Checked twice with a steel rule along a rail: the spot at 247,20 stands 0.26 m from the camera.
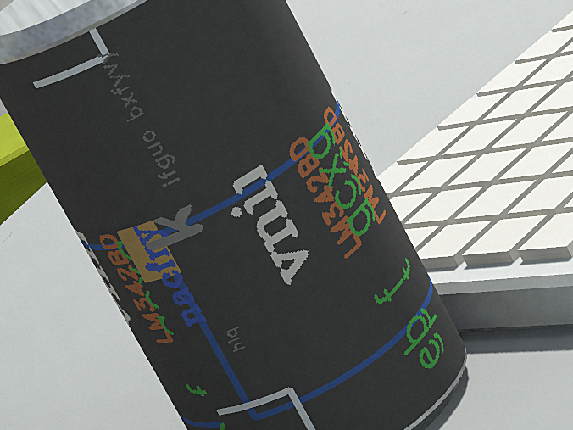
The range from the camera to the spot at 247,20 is 0.26 m.
